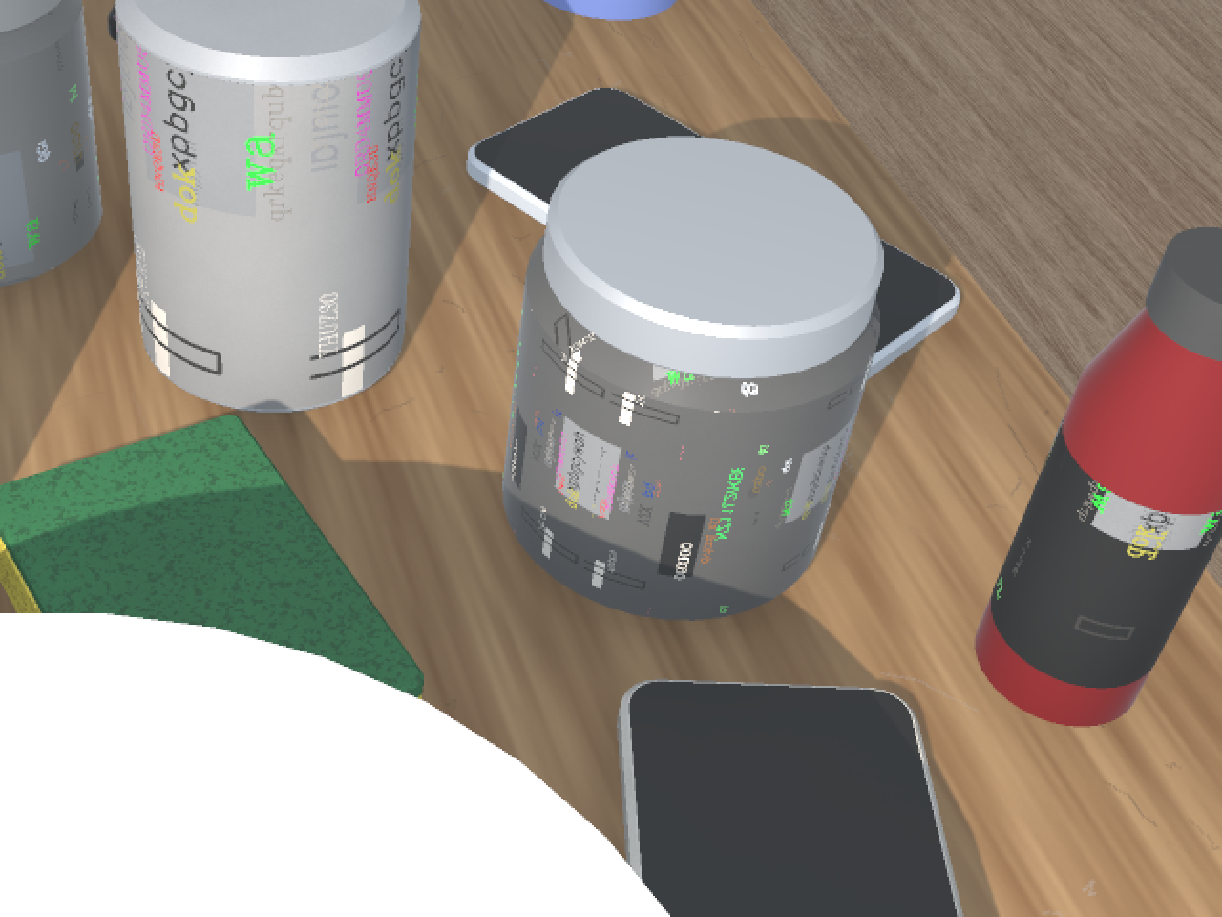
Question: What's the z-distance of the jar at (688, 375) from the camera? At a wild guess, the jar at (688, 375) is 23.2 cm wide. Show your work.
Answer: Actual span ≈ 8.2 cm
Opposite edges: (520, 330), (852, 425)
Apparent span = √((852 − 520)² + (425 − 330)²) = 345 px
Focal length ≈ 1680 px
Depth = focal length × actual span / apparent span = 1680 × 8.2 / 345 = 39.9 cm
